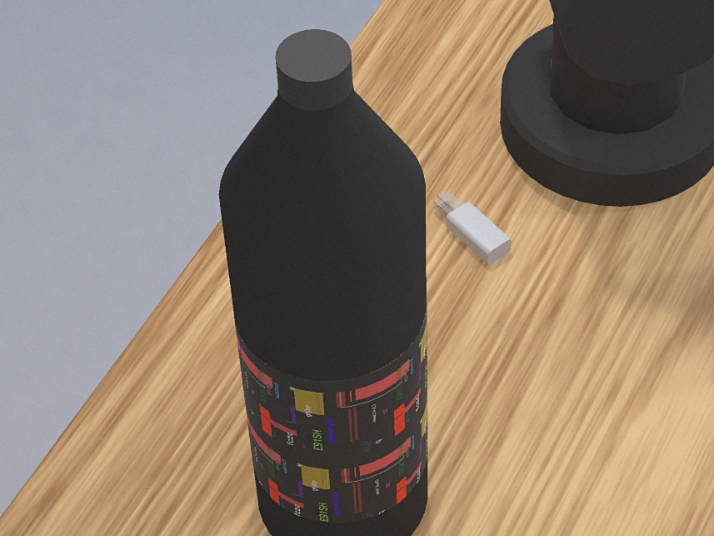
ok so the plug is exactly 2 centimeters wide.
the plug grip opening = 2 centimeters
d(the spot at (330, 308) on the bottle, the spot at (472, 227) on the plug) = 30.1 centimeters
